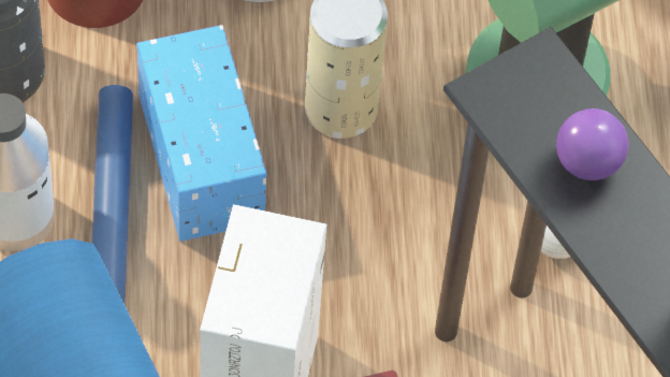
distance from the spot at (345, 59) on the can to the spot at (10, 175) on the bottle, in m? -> 0.24
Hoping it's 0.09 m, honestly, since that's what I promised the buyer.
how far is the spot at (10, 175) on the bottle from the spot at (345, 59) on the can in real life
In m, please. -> 0.24
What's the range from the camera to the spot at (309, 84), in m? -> 2.09
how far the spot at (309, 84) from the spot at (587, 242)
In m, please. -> 0.39
